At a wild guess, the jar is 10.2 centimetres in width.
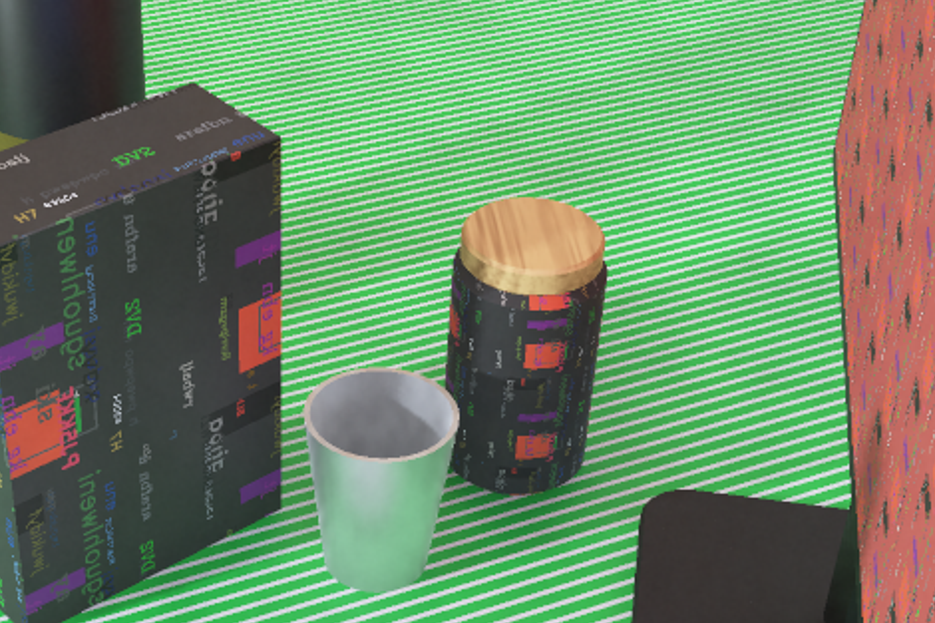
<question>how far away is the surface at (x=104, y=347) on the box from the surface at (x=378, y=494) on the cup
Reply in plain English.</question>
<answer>14.6 centimetres or so.</answer>
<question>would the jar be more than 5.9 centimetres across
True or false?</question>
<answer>True.</answer>
